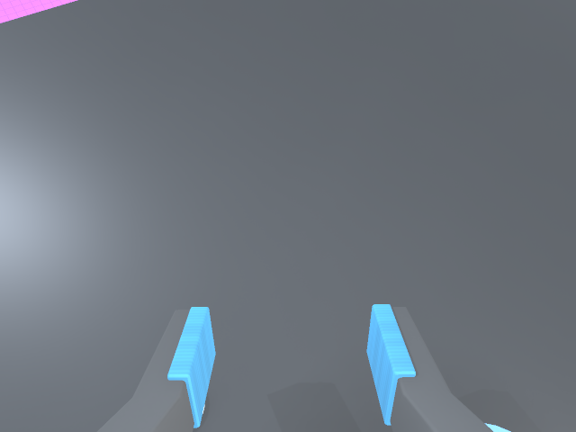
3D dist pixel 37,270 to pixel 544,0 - 36.2 cm
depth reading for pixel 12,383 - 13.6 cm
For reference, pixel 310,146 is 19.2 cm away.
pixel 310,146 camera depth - 19.2 cm
